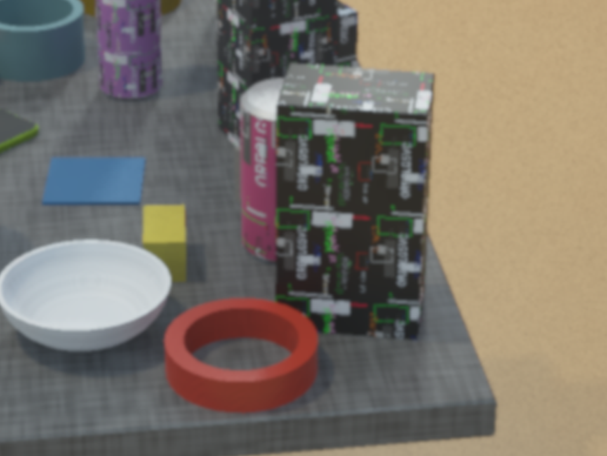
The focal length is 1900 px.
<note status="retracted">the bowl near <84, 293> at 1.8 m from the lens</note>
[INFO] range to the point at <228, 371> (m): 1.22
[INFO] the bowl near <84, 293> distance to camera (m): 1.33
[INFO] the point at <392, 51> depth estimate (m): 3.2
